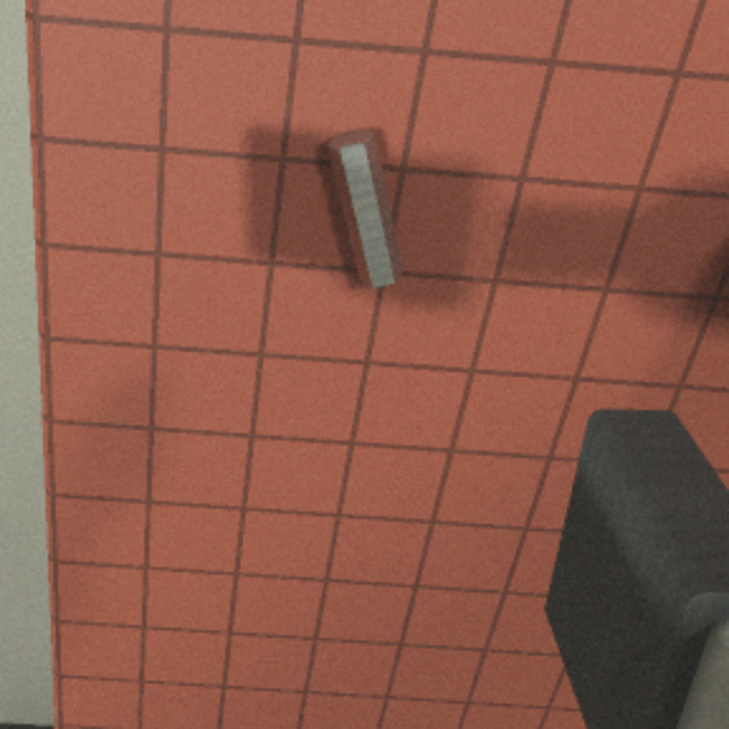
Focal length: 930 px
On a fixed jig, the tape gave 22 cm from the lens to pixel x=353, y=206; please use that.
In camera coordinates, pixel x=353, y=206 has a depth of 22 cm.
